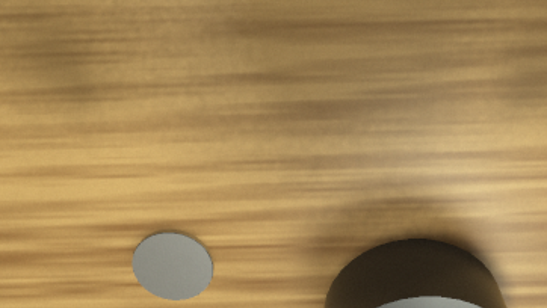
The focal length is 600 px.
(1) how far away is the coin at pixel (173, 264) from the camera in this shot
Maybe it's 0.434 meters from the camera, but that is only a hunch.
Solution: 0.185 meters
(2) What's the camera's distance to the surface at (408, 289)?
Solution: 0.156 meters
